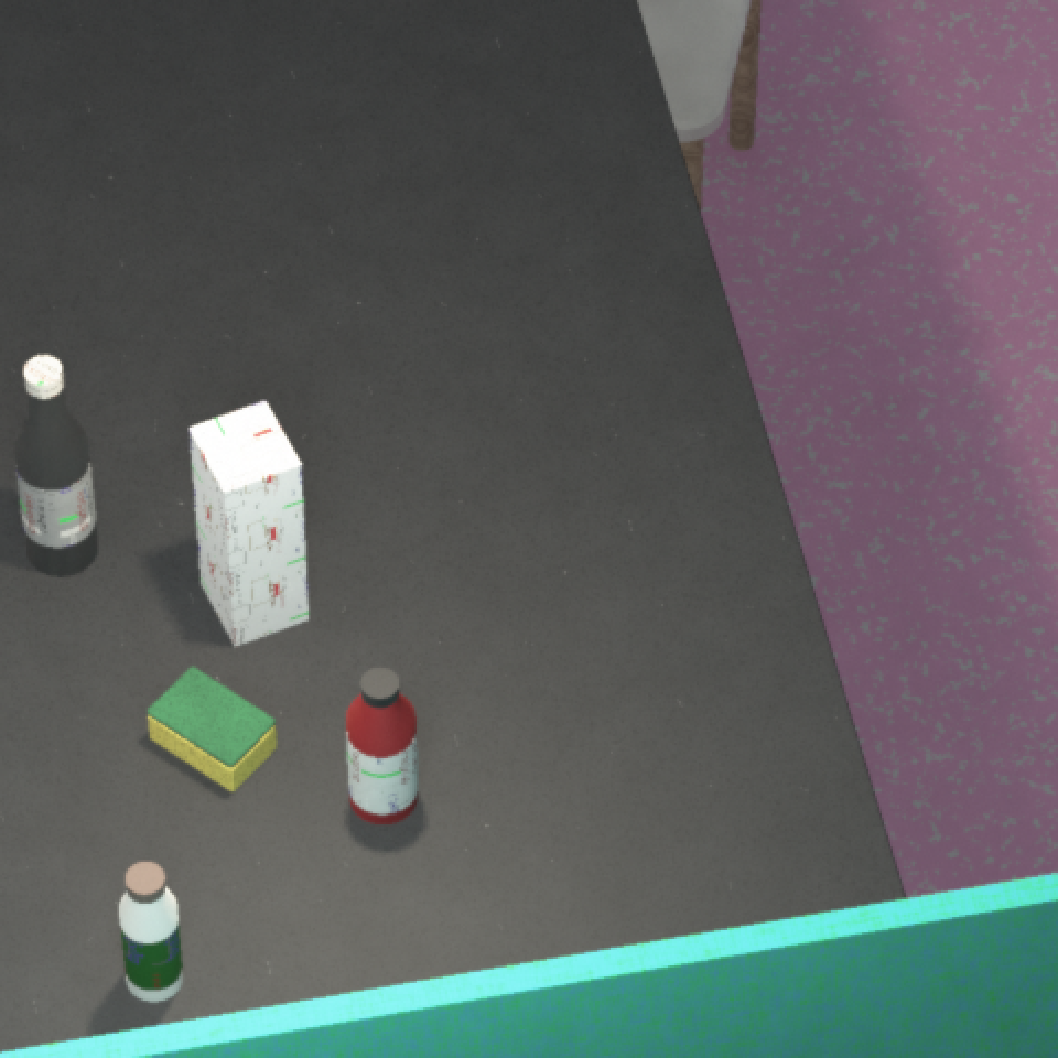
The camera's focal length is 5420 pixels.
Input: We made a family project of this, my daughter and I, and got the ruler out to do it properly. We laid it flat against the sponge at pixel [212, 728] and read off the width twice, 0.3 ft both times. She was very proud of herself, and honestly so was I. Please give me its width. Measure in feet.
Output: 0.3 ft.
